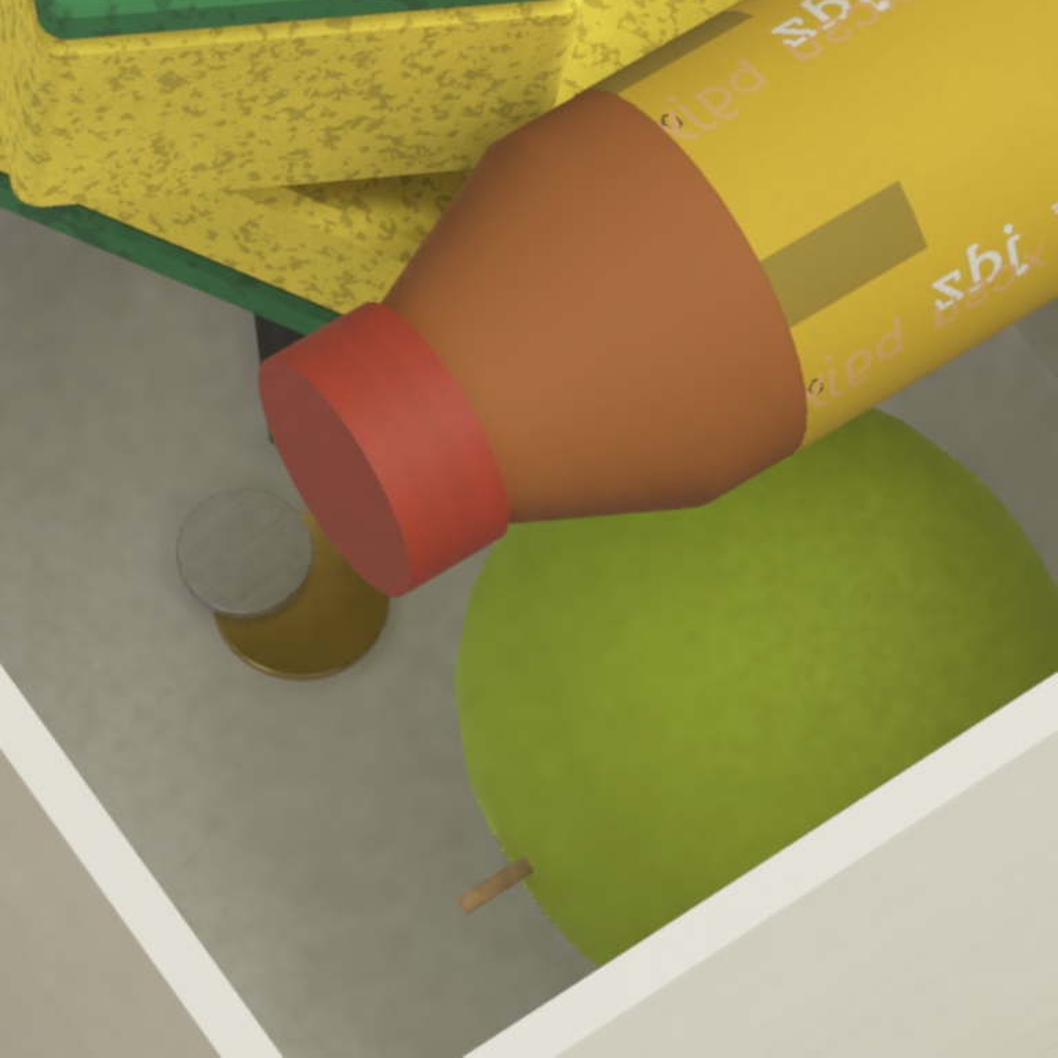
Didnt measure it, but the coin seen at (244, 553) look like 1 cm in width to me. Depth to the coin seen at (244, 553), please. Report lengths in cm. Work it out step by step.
Physical size ≈ 1.9 cm
Edges: (177, 553), (312, 553)
Apparent size = 312 − 177 = 135 px
Focal length ≈ 6600 px
Depth = focal length × physical size / apparent size = 6600 × 1.9 / 135 = 92.9 cm
